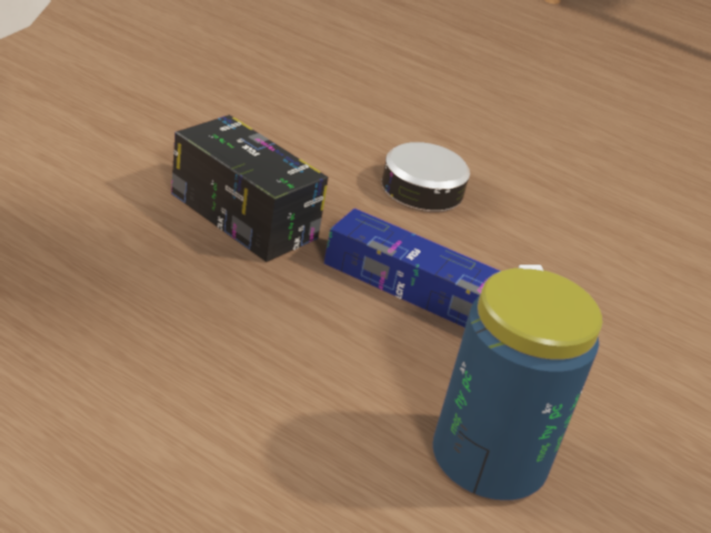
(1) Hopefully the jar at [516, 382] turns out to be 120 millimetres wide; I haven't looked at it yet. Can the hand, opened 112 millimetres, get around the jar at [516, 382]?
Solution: Yep.
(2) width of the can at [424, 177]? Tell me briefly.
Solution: Probably around 82 millimetres.
